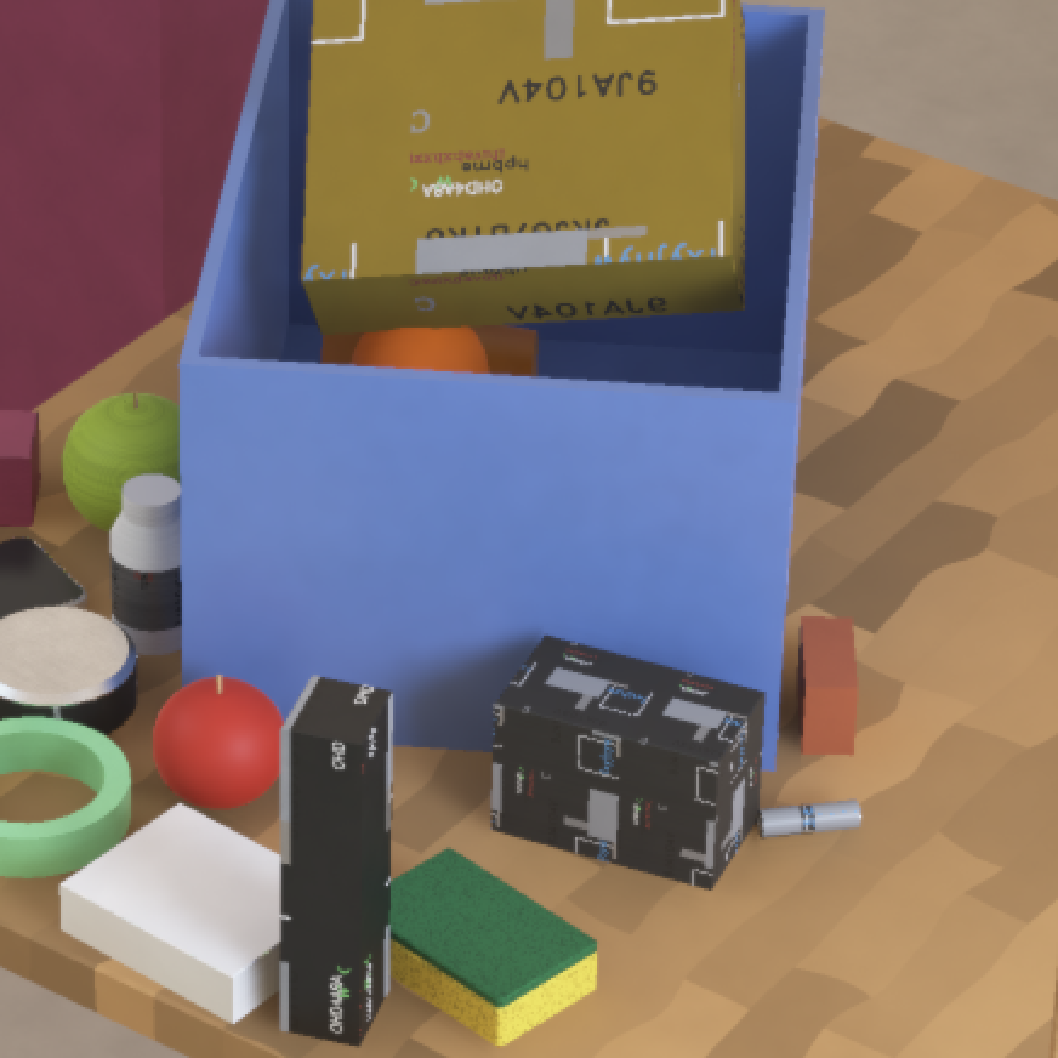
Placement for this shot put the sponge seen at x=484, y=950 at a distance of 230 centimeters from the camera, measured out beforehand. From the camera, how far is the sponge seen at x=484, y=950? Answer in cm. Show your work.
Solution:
Depth = 230.0 cm (your figure)
So the depth is 230.0 cm.
